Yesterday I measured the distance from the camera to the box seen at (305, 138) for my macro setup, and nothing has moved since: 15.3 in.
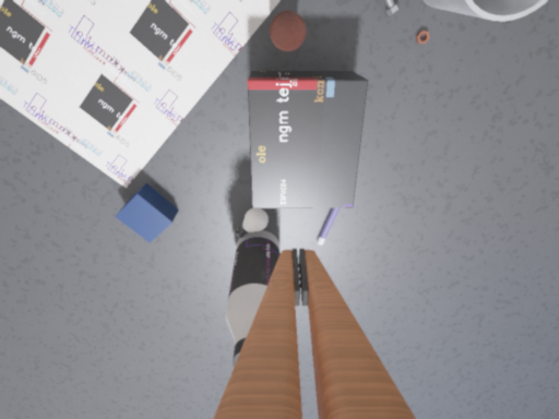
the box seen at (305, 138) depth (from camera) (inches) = 15.3
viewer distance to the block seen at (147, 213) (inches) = 18.9
